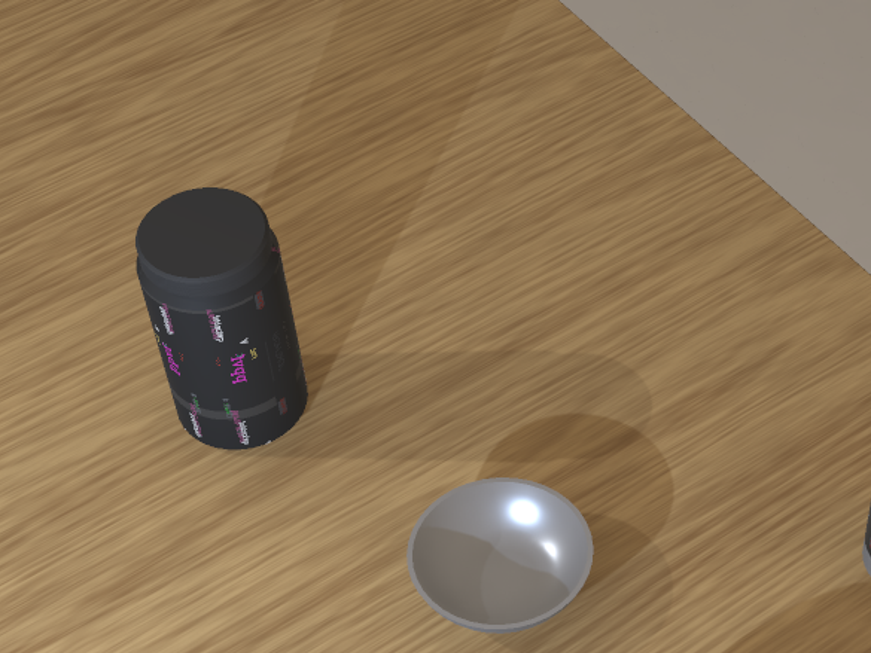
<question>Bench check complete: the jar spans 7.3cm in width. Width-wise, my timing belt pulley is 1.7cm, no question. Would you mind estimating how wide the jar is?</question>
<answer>7.3cm.</answer>
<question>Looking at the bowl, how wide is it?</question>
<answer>9.2cm.</answer>
